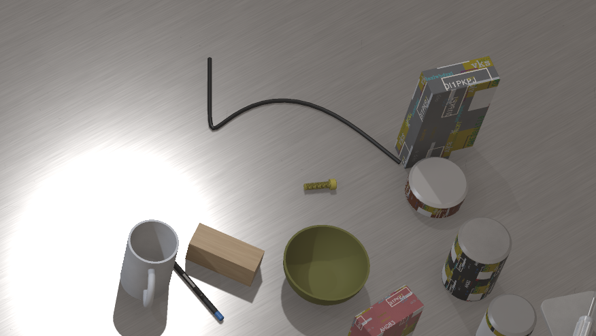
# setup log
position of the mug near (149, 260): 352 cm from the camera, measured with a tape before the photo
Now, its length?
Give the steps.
Distance from the camera = 352.0 cm, as given
Opposite edges: (139, 298), (158, 220)
Span in the image = √((158 - 139)² + (298 - 220)²) = 80 px
Focal length ≈ 2520 px
Real span = distance from the camera × span in the image / focal length = 352.0 × 80 / 2520 = 11.2 cm
